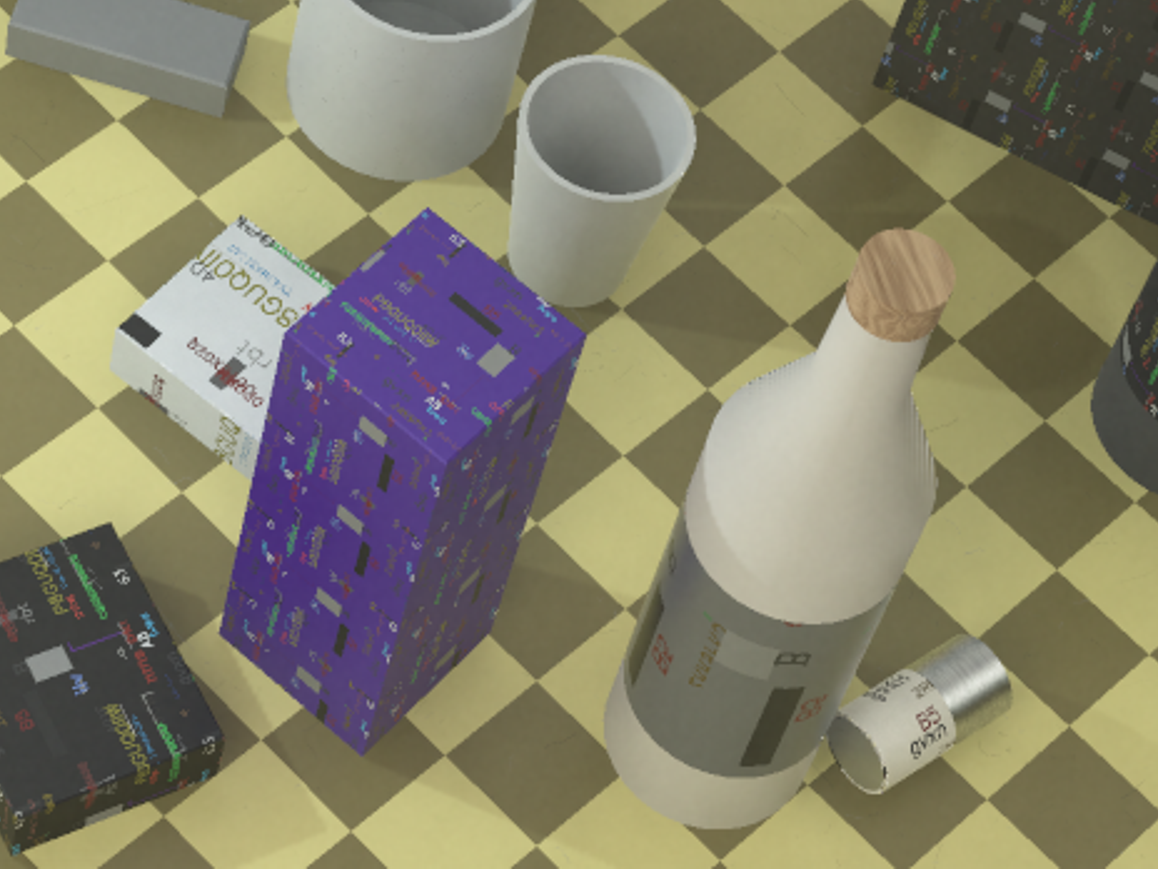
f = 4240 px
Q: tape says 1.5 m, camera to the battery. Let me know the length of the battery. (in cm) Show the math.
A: Distance from the camera = 150.0 cm, as given
Opposite edges: (840, 763), (998, 663)
Apparent size = √((998 − 840)² + (763 − 663)²) = 187 px
Actual size = distance from the camera × apparent size ÷ focal length = 150.0 × 187 ÷ 4240 = 6.6 cm
